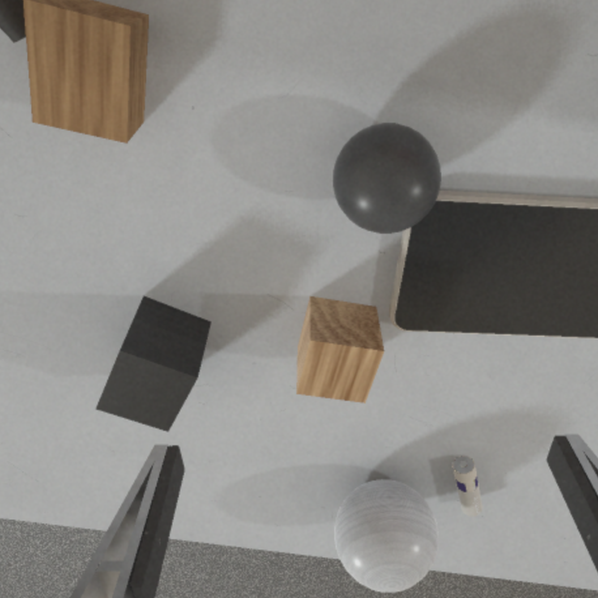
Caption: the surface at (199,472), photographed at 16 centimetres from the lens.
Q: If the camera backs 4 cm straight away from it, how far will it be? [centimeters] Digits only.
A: 20
